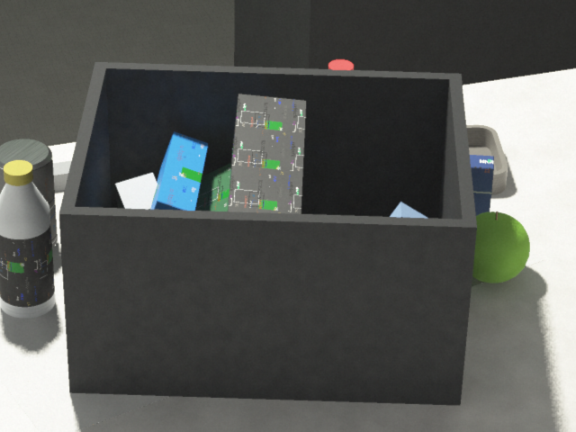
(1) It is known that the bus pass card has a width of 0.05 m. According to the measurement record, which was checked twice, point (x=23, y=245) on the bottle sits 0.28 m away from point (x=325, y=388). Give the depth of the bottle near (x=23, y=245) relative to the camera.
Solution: 1.53 m
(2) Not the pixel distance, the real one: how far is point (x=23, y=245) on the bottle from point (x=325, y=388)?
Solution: 0.28 m
